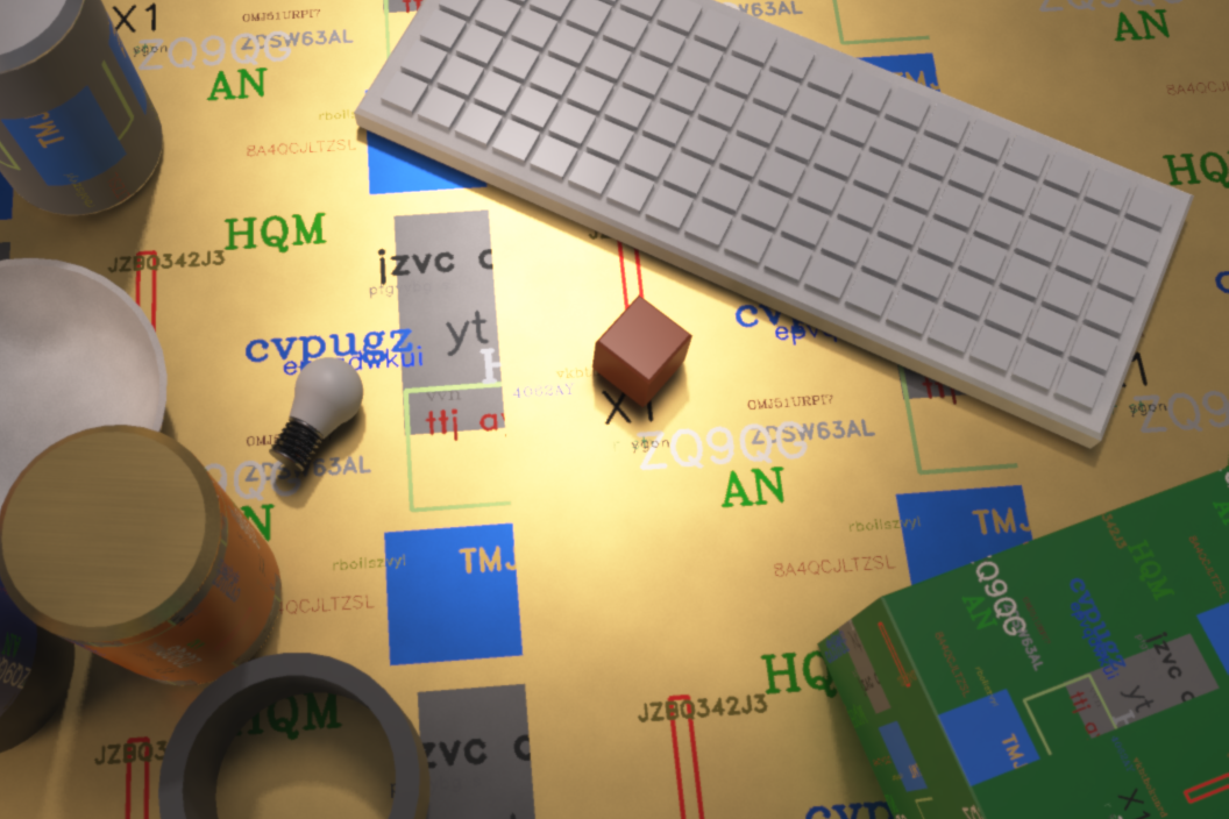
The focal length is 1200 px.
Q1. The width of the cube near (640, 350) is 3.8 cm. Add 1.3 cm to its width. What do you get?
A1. 5.1 cm

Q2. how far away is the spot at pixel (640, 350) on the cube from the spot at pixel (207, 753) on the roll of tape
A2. ~27.4 cm

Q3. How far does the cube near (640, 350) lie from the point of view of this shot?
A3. ~58.2 cm

